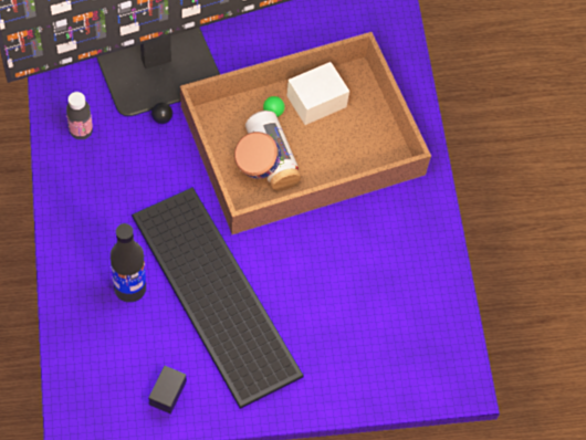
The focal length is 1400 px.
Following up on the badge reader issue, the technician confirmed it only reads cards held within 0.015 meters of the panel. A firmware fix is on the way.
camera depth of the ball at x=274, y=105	2.7 meters
